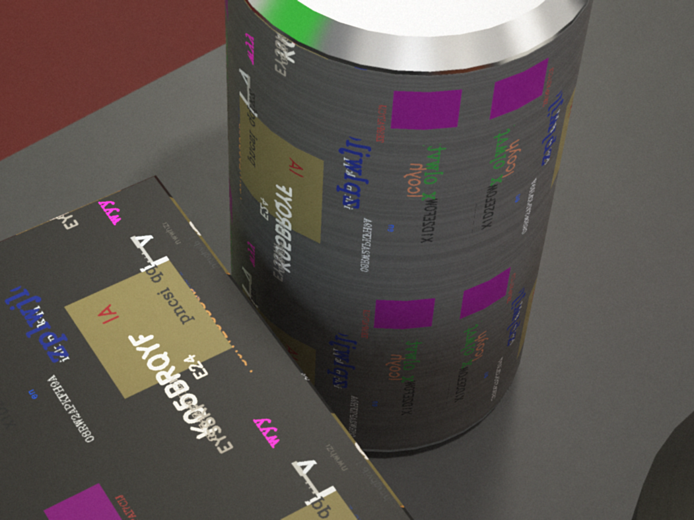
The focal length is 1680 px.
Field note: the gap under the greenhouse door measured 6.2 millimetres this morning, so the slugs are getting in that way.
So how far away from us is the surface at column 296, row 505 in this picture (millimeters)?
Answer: About 269 millimetres.
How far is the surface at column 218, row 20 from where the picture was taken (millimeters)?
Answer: About 1378 millimetres.
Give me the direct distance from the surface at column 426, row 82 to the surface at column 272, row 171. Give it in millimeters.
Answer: About 43 millimetres.
